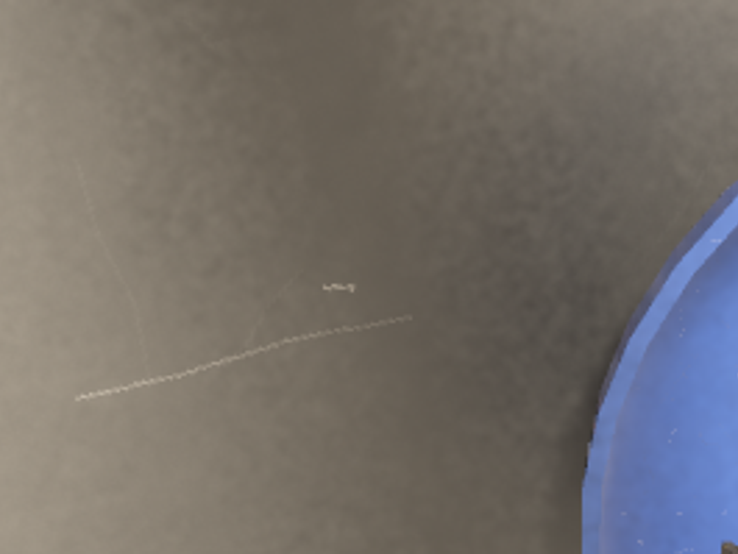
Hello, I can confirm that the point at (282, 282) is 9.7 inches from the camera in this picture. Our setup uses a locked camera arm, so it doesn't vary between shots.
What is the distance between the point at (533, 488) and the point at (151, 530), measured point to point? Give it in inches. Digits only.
3.5
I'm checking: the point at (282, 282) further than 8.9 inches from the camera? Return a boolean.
true
